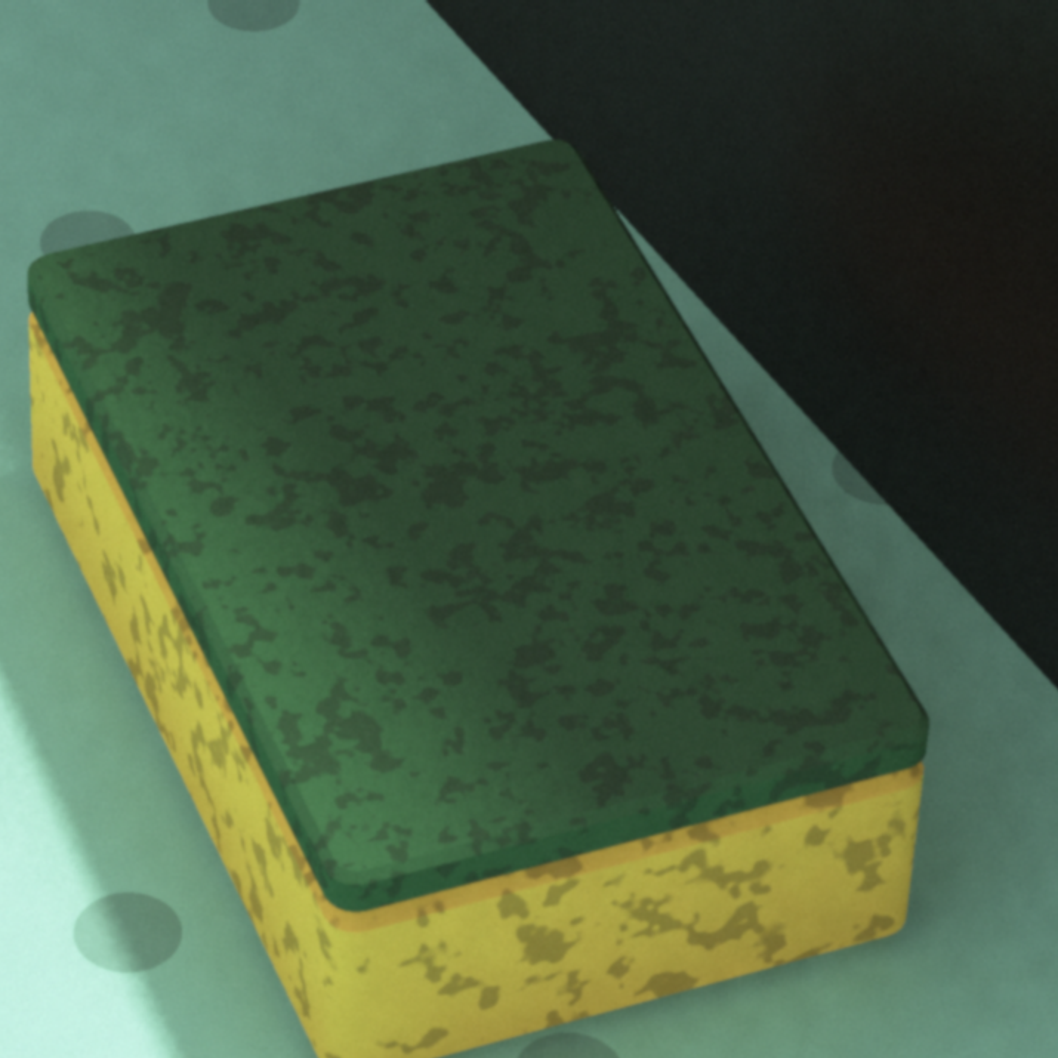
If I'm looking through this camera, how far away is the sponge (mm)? approx. 613 mm
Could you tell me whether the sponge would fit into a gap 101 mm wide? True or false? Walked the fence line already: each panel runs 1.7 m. true
